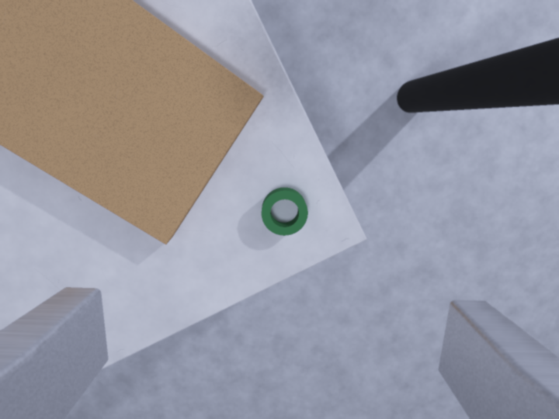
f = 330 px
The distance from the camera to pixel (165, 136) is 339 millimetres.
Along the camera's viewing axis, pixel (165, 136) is 339 millimetres out.
